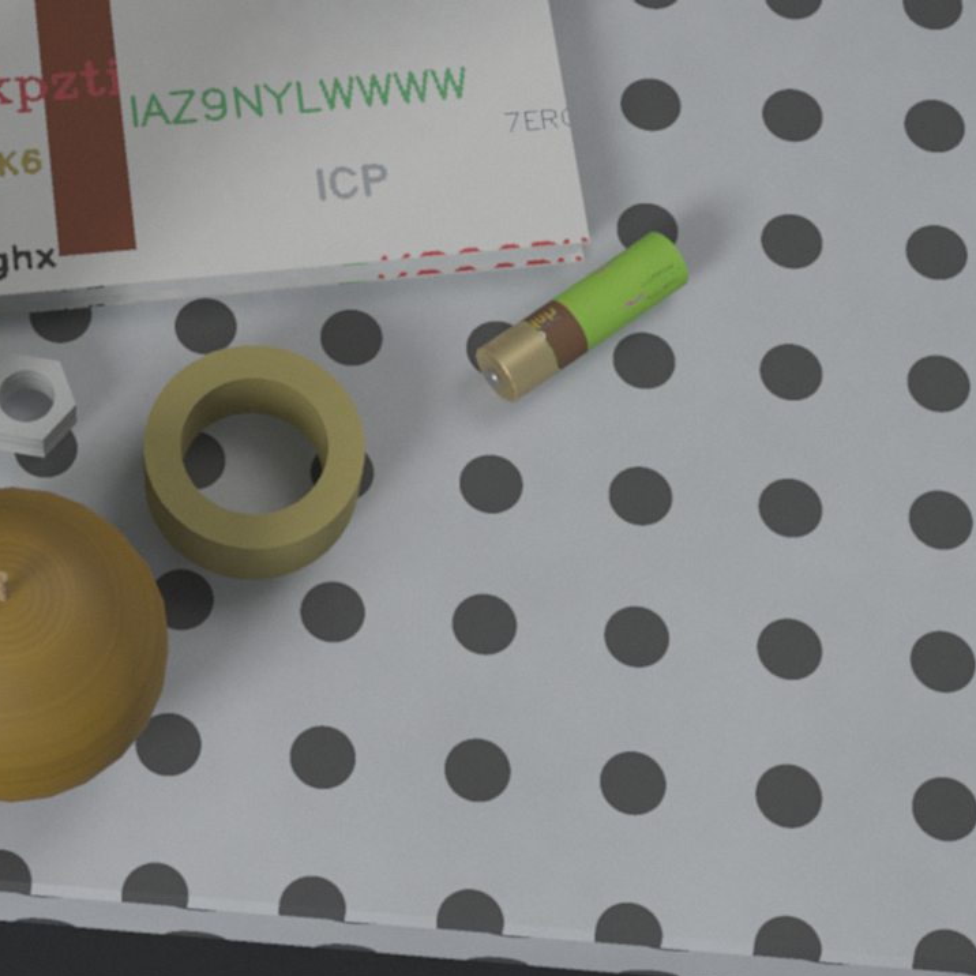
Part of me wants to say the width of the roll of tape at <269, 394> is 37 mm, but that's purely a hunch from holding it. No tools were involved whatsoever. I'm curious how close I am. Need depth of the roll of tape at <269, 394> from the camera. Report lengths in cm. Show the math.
True span ≈ 4.7 cm
Edge pixels: (145, 462), (363, 462)
Span in pixels = 363 - 145 = 218 px
Focal length ≈ 2760 px
Depth = focal length · true span / span in pixels = 2760 · 4.7 / 218 = 59.5 cm
